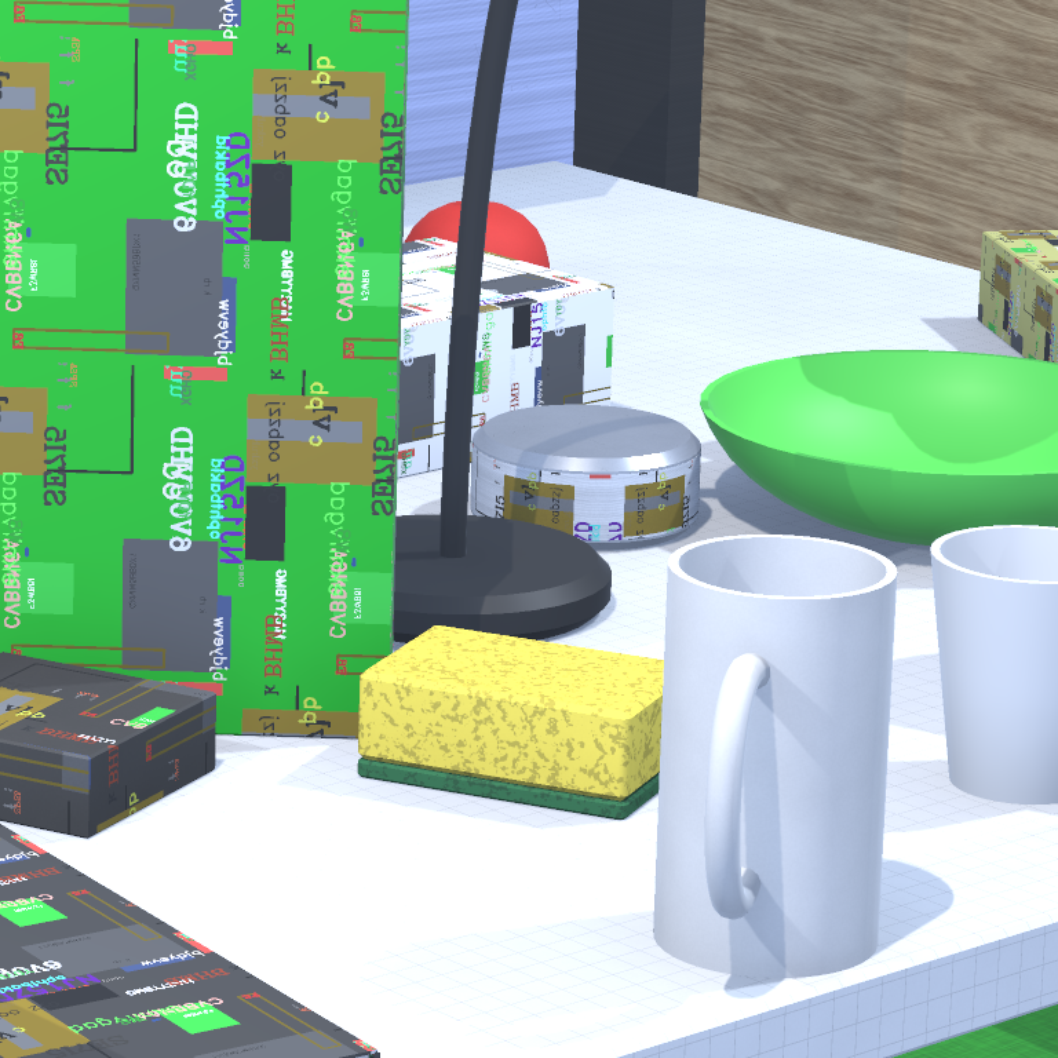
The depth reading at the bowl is 6.9 feet.
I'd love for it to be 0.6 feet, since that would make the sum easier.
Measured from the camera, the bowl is 6.9 feet away.
